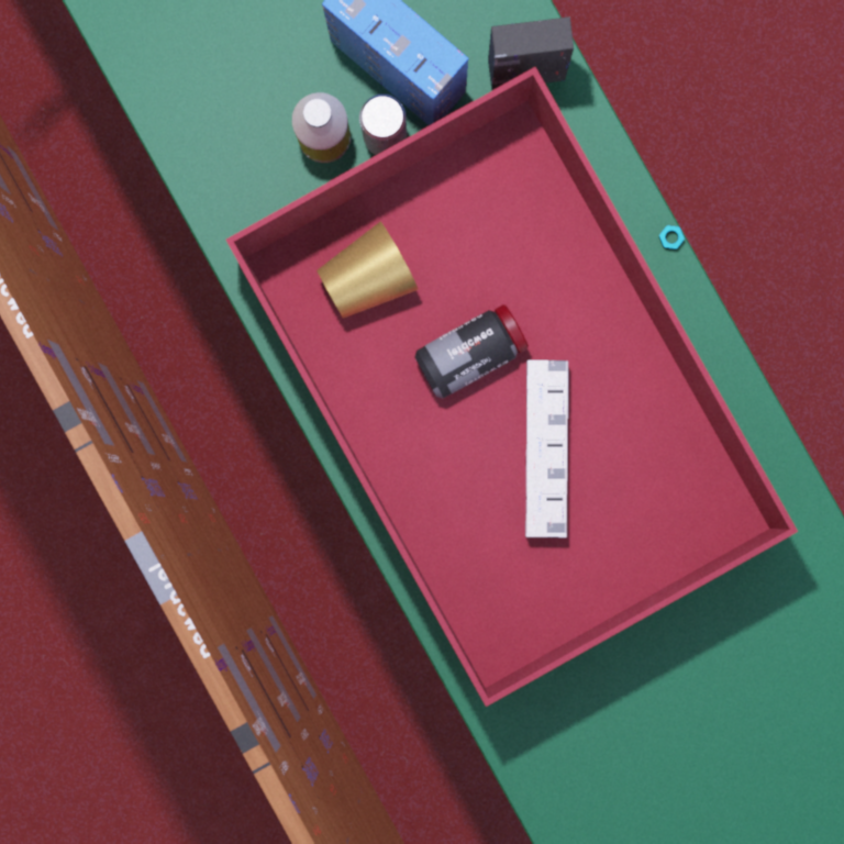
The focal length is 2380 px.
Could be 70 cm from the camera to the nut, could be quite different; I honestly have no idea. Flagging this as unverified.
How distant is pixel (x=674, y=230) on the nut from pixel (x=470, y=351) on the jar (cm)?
29 cm
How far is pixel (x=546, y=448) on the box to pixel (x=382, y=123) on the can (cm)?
43 cm
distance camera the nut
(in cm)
283 cm
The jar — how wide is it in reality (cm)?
6 cm
